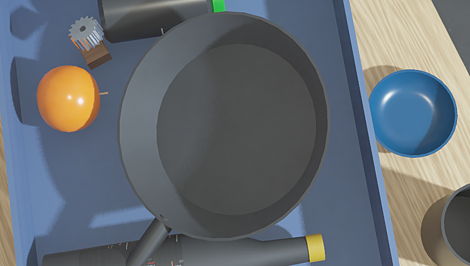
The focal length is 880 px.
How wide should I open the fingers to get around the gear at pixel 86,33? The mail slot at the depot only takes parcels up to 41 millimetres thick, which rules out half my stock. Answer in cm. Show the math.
Distance from the camera ≈ 98.0 cm
Edges: (73, 43), (98, 23)
Size in pixels = √((98 - 73)² + (43 - 23)²) = 32 px
Actual size = distance from the camera · size in pixels / focal length = 98.0 · 32 / 880 = 3.6 cm
